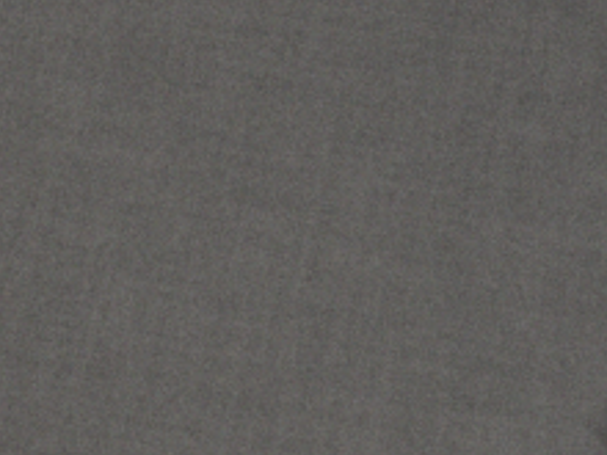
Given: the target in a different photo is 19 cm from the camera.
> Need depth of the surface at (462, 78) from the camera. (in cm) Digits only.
50.6
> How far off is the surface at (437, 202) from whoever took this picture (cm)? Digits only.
48.5
